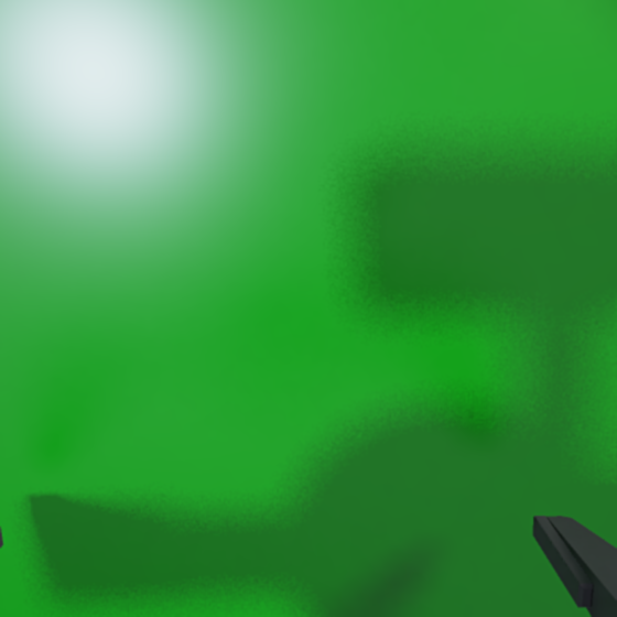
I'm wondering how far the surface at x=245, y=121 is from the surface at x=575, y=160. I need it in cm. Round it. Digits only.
6
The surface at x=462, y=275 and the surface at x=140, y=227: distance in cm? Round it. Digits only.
6
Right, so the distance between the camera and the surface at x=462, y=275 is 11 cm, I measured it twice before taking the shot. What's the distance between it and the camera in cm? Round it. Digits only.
11
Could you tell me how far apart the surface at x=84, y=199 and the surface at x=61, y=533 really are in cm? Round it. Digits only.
7
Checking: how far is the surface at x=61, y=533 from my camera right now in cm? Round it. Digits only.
12
